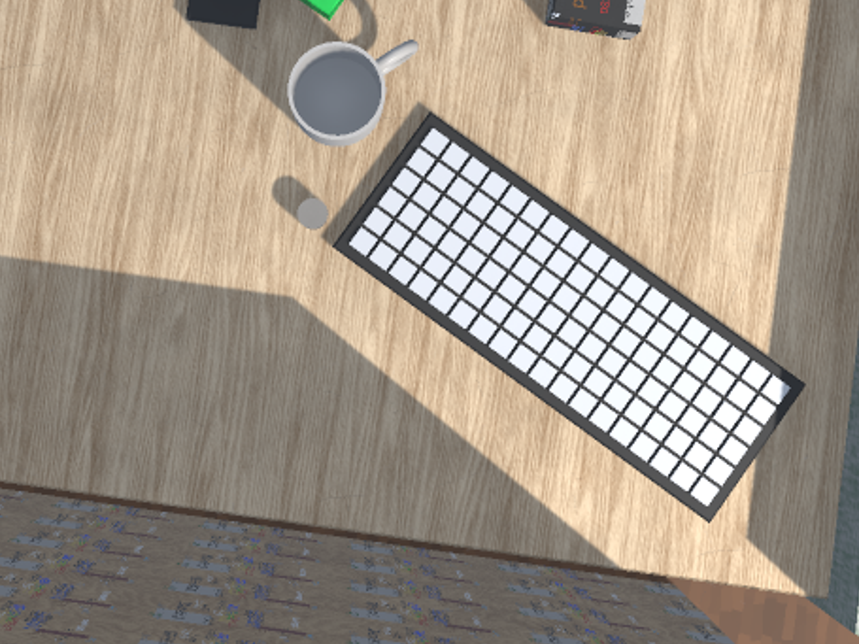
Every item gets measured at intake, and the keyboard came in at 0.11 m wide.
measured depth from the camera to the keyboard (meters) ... 1.58
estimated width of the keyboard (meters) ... 0.11
